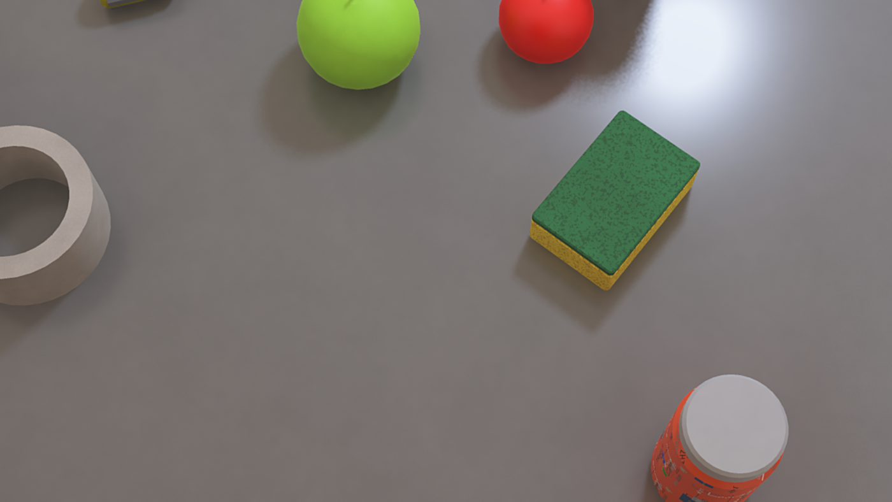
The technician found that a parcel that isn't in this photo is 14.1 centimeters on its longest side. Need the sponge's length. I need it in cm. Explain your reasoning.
Depth ≈ 86.6 cm
Endpoints: (563, 260), (662, 137)
Size in pixels = √((662 - 563)² + (260 - 137)²) = 158 px
Focal length ≈ 1340 px
Real size = depth × size in pixels / focal length = 86.6 × 158 / 1340 = 10.2 cm
